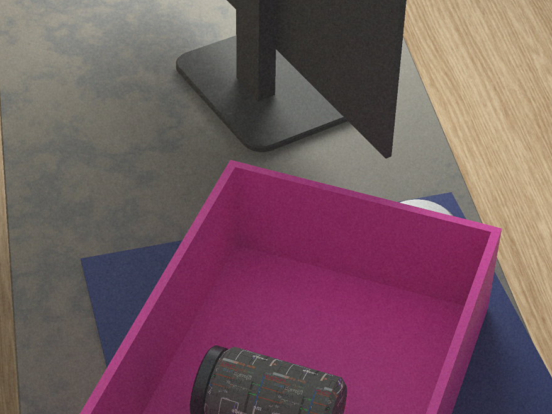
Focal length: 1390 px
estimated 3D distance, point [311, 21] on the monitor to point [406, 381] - 0.45 m
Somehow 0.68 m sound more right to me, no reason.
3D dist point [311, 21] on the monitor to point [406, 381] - 0.45 m
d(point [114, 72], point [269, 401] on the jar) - 0.65 m
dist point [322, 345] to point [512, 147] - 1.65 m
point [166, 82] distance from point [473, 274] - 0.53 m
